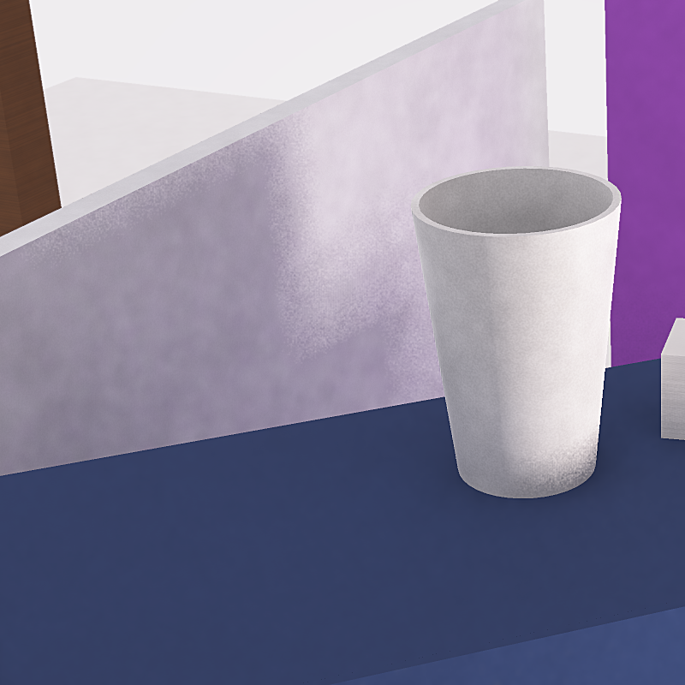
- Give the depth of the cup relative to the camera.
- Its depth is about 62 centimetres.
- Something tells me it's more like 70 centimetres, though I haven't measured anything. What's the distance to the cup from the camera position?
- I'd estimate 62 centimetres.
